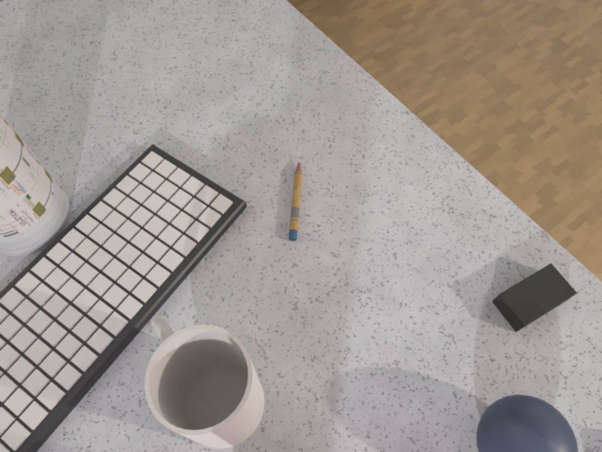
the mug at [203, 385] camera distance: 17.3 inches.
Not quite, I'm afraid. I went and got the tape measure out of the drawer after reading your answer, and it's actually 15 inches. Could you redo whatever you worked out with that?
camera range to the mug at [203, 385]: 15 inches.
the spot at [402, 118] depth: 19.8 inches.
